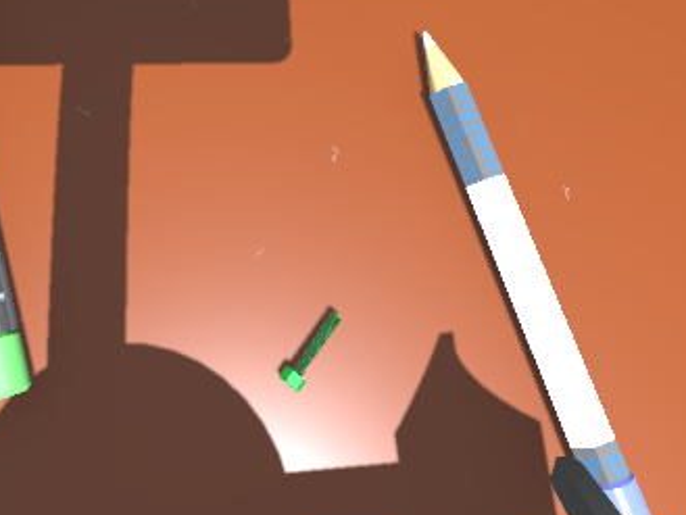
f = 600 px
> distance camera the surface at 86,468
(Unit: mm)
Estimated at 123 millimetres.
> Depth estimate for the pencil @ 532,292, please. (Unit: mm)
About 141 millimetres from the camera.
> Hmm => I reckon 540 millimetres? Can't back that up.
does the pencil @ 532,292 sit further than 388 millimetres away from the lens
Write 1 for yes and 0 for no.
0
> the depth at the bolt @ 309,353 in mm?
Its depth is about 134 millimetres.
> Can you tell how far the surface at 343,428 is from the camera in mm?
The camera is 137 millimetres from the surface at 343,428.
